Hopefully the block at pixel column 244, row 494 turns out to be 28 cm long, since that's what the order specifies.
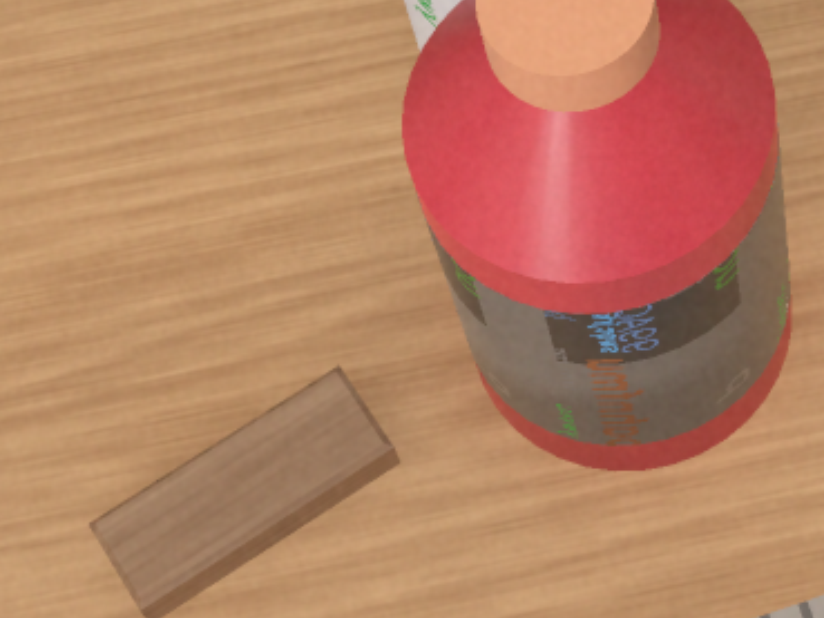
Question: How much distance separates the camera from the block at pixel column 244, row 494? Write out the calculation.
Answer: True span ≈ 5.8 cm
Edge pixels: (119, 574), (372, 413)
Span in the image = √((372 - 119)² + (574 - 413)²) = 300 px
Focal length ≈ 2790 px
Distance = focal length × true span / span in the image = 2790 × 5.8 / 300 = 53.9 cm
